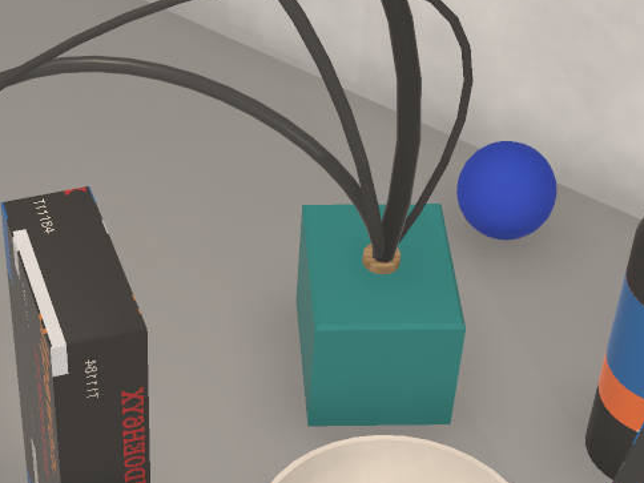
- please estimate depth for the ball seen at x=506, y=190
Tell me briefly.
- It's 93.2 centimeters away.
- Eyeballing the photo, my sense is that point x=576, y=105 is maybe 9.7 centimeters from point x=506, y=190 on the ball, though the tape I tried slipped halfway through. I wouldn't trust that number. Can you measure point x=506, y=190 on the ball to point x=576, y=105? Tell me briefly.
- It's about 9.8 centimeters.
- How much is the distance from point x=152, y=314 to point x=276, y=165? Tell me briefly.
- 15 centimeters or so.
